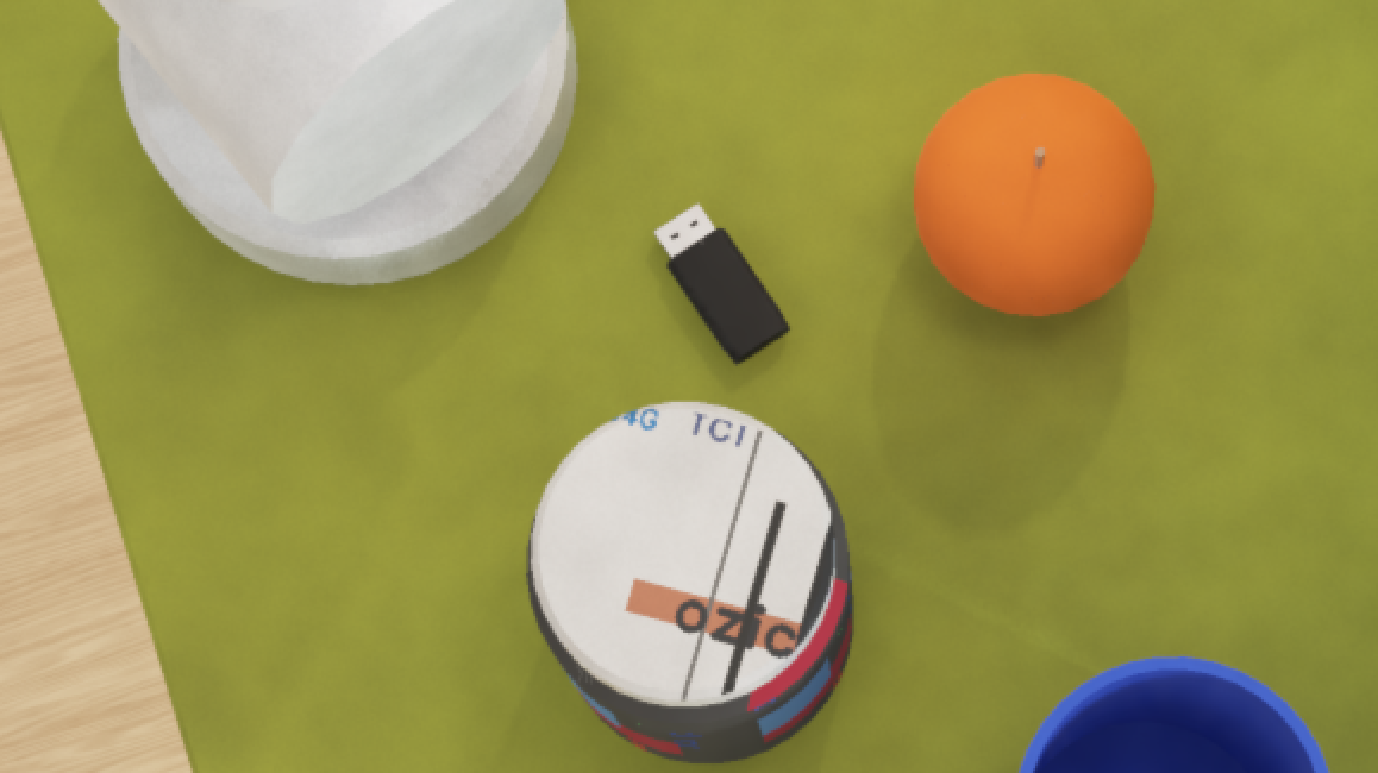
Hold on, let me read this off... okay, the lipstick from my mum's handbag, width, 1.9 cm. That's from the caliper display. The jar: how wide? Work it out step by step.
Distance from the camera ≈ 79.0 cm
Edges: (529, 582), (850, 582)
Size in pixels = 850 − 529 = 321 px
Focal length ≈ 3390 px
True size = distance from the camera × size in pixels ÷ focal length = 79.0 × 321 ÷ 3390 = 7.5 cm
